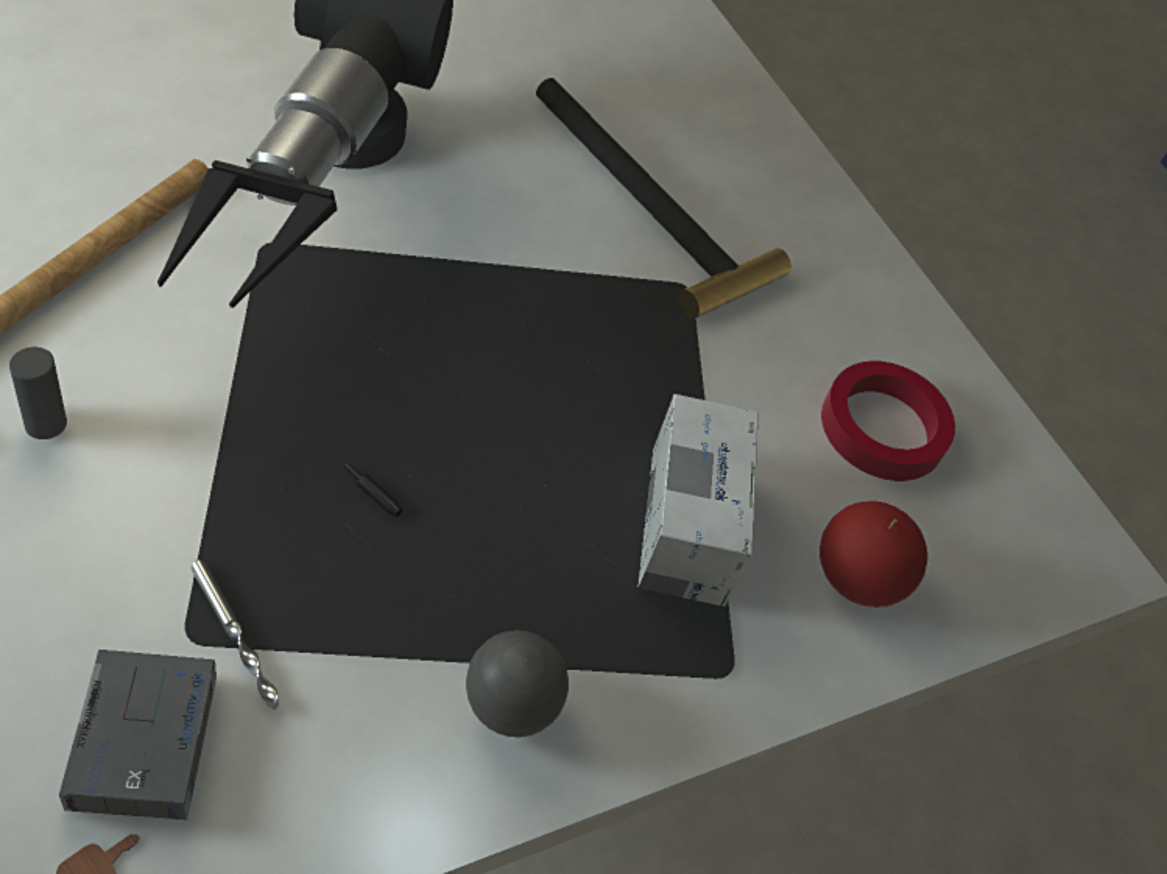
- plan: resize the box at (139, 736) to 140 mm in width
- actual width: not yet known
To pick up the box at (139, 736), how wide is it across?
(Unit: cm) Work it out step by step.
Distance ~ 77.2 cm
Opposite edges: (78, 722), (202, 747)
Size in pixels = sqrt((202 - 78)**2 + (747 - 722)**2) = 126 px
Focal length ~ 1270 px
Physical size = distance * size in pixels / focal length = 77.2 * 126 / 1270 = 7.7 cm
